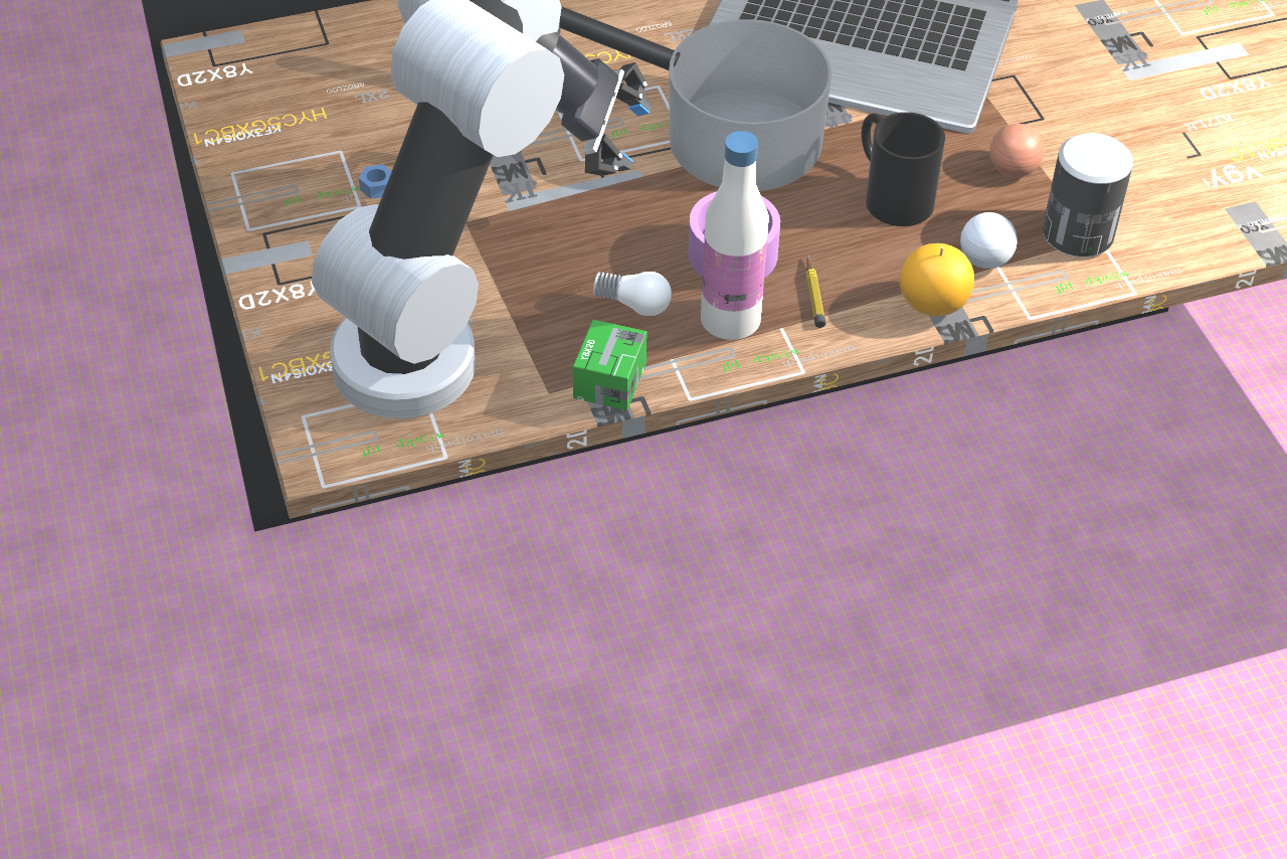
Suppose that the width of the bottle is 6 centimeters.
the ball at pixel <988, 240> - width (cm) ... 6
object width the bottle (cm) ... 6
